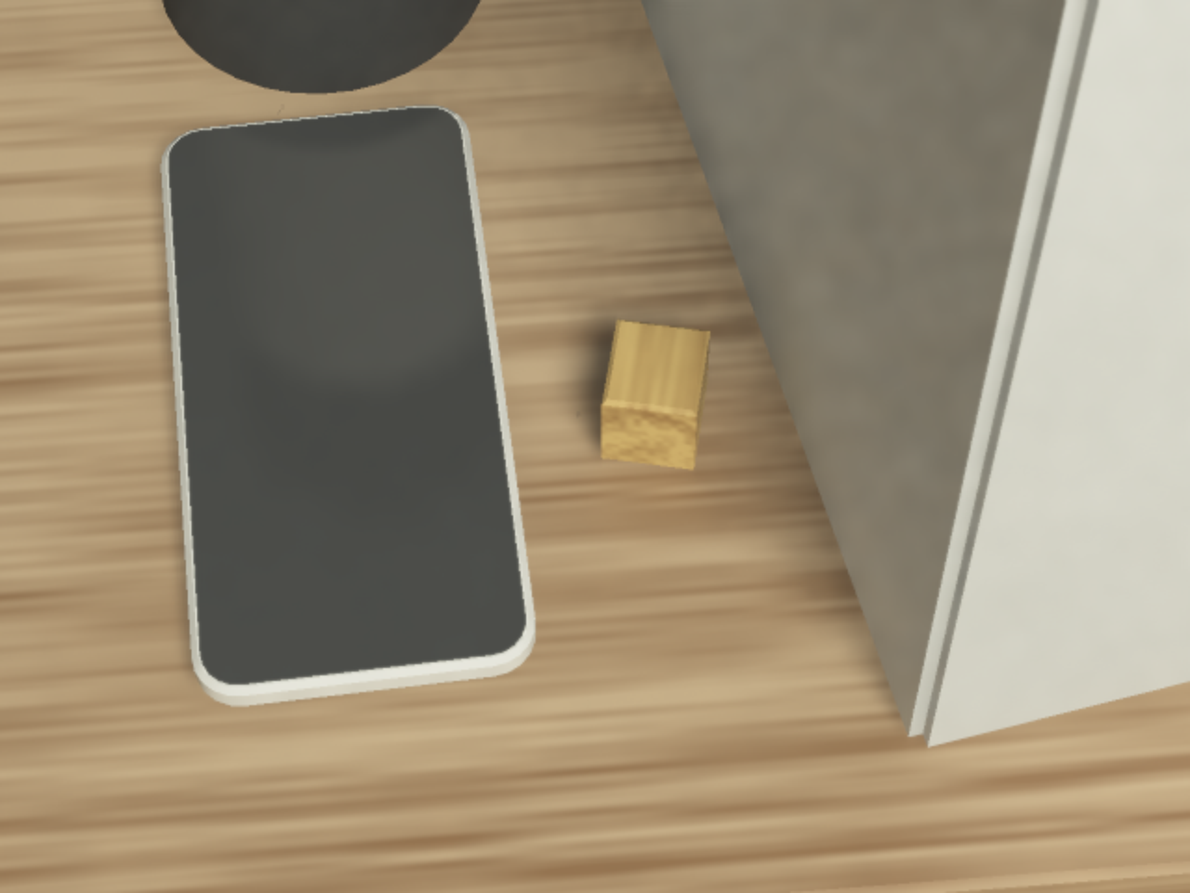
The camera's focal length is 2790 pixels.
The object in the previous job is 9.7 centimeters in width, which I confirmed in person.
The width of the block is 2.3 centimeters.
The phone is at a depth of 66 centimeters.
